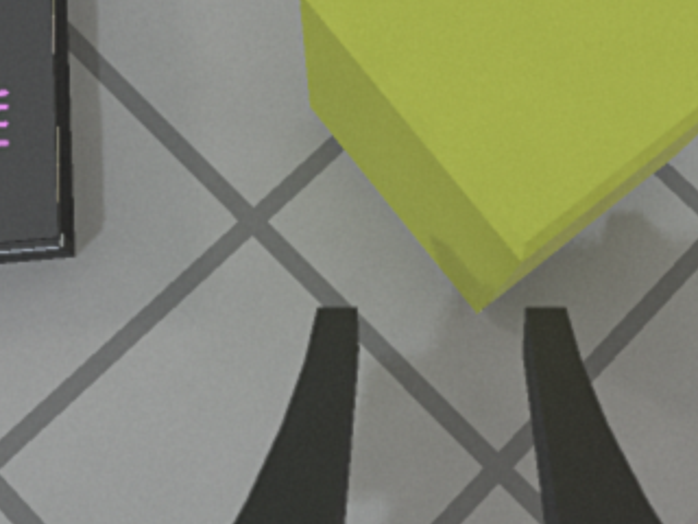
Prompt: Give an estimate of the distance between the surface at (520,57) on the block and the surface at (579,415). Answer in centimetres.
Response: 5 centimetres

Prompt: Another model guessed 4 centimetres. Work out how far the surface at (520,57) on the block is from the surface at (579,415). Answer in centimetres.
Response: 5 centimetres

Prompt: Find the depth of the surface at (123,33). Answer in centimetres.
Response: 17 centimetres

